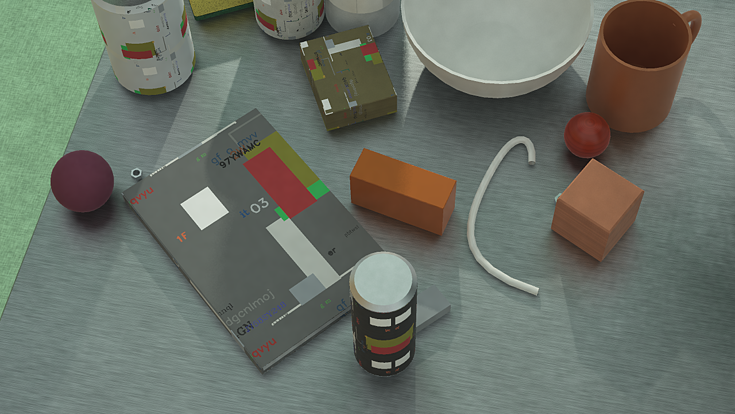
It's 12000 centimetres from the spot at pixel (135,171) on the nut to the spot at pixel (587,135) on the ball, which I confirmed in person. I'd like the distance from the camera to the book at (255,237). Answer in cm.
114.3 centimetres
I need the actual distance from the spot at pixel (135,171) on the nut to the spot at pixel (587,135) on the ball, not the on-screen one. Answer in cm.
It looks closer to 42.1 centimetres, so I'd double-check that 12000 centimetres.
